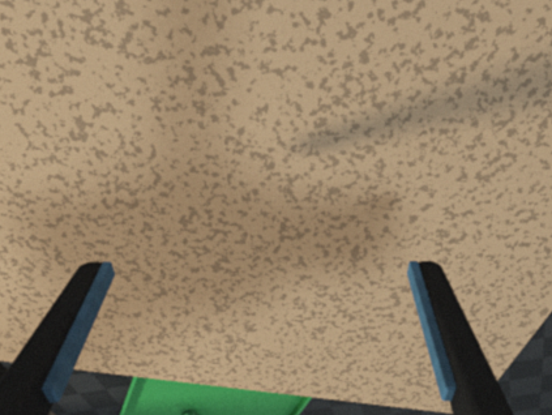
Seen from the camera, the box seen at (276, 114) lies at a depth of 14.1 cm.
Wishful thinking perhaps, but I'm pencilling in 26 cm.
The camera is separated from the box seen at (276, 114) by 14.1 cm.
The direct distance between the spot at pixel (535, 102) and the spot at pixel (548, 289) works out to 9 cm.
